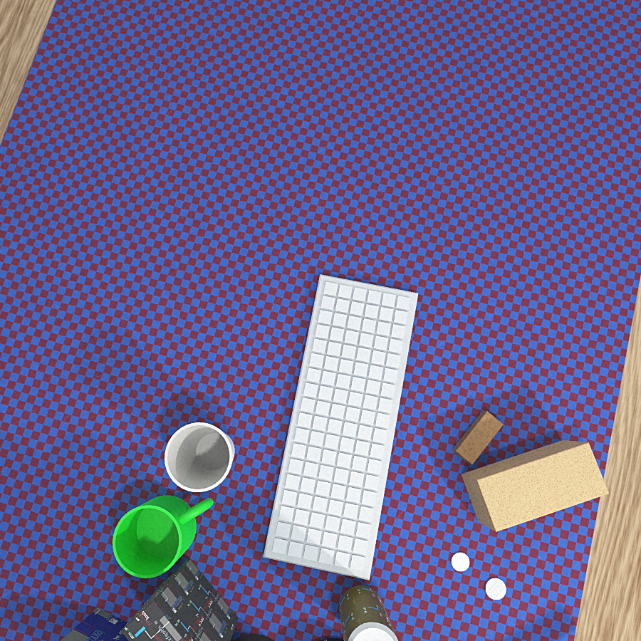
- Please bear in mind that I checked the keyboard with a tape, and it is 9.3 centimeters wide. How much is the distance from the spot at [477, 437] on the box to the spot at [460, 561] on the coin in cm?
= 10.9
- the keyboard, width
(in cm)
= 9.3
